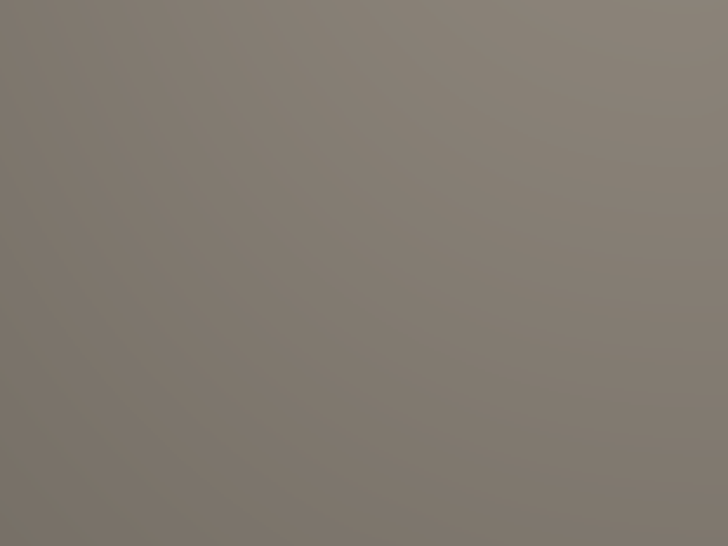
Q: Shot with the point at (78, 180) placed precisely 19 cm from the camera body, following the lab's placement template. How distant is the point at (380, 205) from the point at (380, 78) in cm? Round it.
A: 3 cm
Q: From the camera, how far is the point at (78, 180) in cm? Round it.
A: 19 cm
